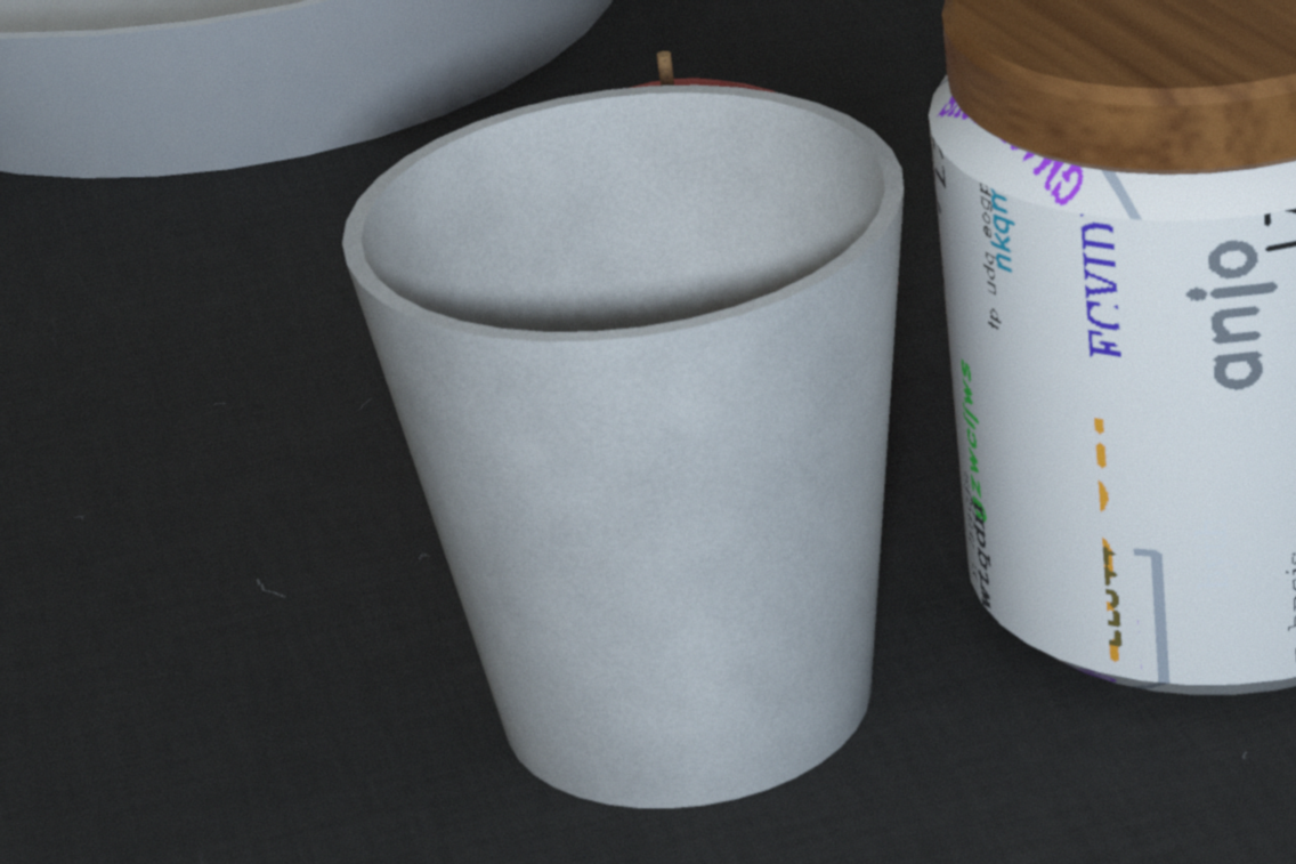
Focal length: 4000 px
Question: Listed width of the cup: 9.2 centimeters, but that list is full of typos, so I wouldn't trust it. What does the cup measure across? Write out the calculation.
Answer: Distance from the camera ≈ 64.1 cm
Endpoints: (434, 519), (891, 364)
Span in pixels = √((891 − 434)² + (519 − 364)²) = 483 px
True span = distance from the camera × span in pixels ÷ focal length = 64.1 × 483 ÷ 4000 = 7.7 cm
